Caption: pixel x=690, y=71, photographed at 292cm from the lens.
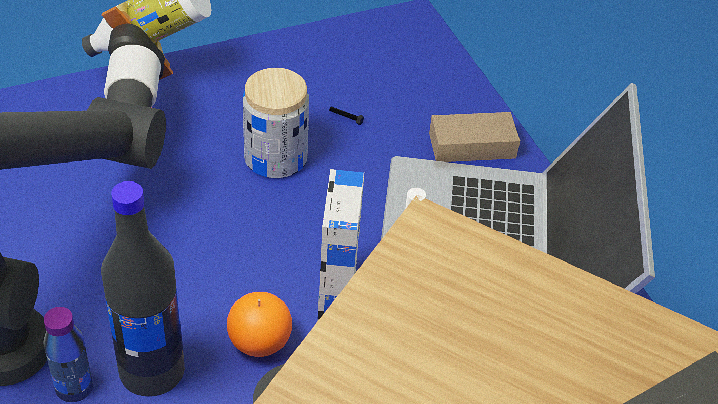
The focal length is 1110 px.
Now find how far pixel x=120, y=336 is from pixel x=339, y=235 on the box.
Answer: Straight line: 26cm.
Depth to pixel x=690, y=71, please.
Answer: According to the information above, 292cm.
